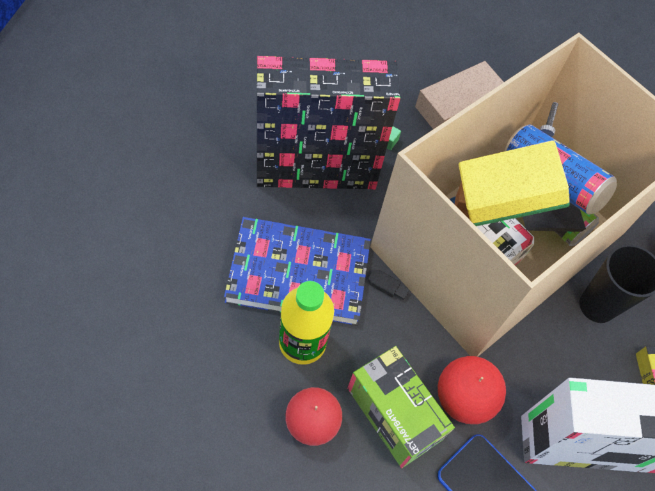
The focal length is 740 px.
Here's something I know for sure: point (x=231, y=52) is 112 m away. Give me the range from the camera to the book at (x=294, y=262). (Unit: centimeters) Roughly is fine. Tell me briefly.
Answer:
Depth: 94 centimeters.
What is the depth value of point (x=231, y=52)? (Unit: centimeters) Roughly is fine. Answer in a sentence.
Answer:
112 m can't be right. It looks like about 112 centimeters.
